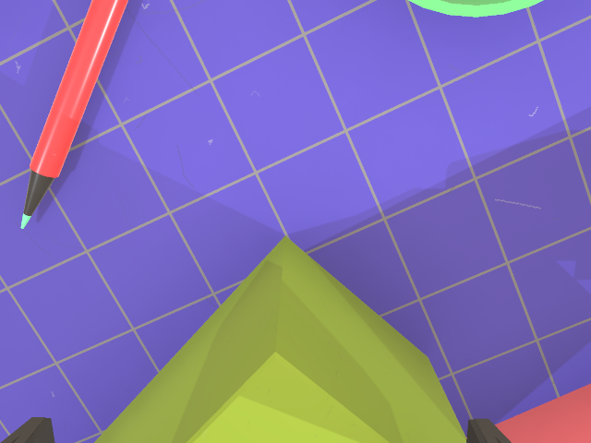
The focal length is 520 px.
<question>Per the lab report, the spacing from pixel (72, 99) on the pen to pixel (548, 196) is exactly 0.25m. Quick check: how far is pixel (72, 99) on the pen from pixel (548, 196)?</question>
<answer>It's 0.25m, as stated.</answer>
